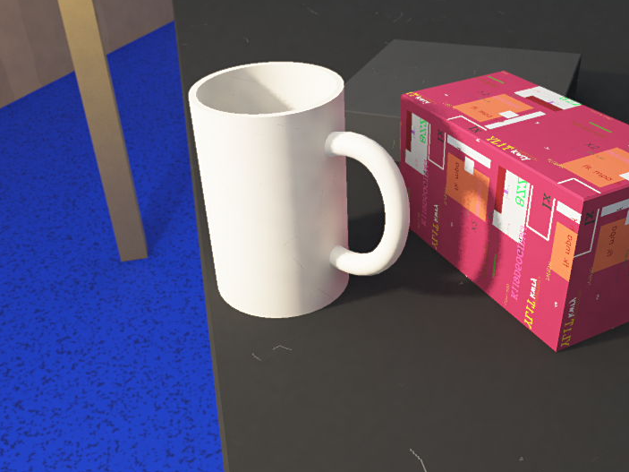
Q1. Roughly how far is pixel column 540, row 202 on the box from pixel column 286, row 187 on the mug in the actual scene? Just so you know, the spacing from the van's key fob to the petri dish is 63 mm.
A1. 102 mm

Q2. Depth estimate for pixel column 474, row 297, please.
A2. 326 mm

